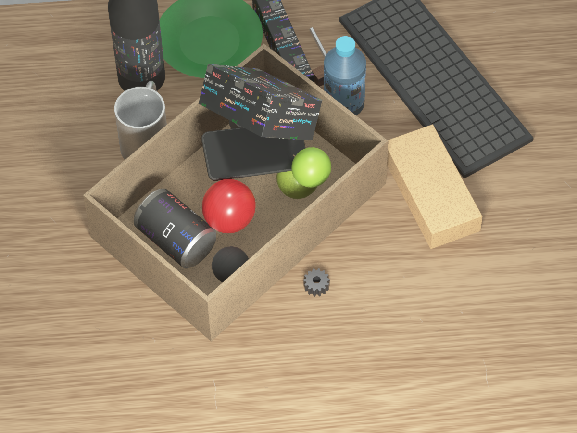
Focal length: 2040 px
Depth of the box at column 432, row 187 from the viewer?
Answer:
approx. 3.09 m
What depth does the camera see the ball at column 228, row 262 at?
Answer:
approx. 3.02 m
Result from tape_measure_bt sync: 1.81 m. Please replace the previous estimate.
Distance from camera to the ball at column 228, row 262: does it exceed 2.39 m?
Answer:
no
